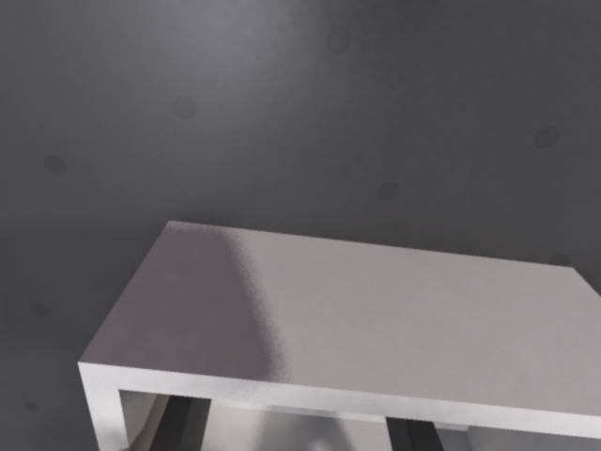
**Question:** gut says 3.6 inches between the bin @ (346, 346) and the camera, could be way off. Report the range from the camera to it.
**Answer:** 3.8 inches

